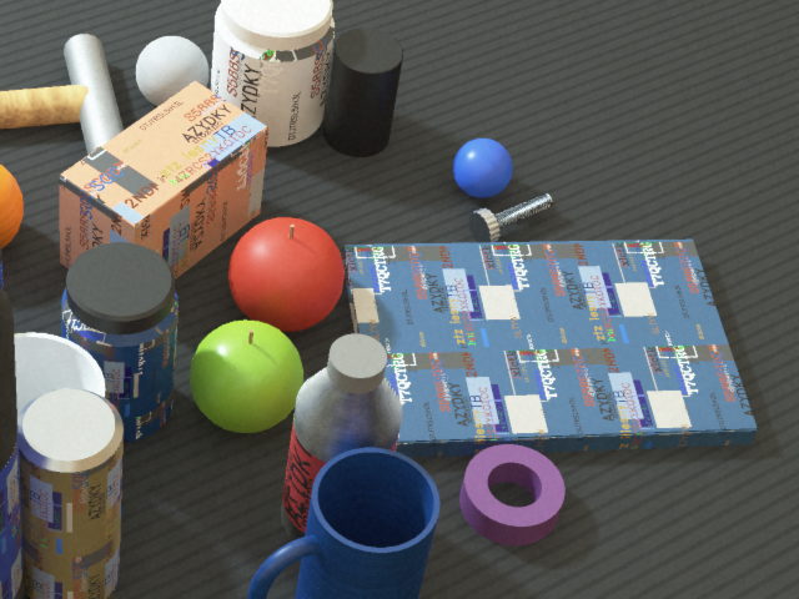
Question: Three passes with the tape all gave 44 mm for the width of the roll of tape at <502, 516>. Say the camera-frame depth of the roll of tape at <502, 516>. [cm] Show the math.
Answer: Actual size ≈ 4.4 cm (as stated)
Opposite edges: (464, 479), (560, 511)
Size in pixels = √((560 − 464)² + (511 − 479)²) = 101 px
Focal length ≈ 1850 px
Depth = focal length × actual size ÷ size in pixels = 1850 × 4.4 ÷ 101 = 80.6 cm
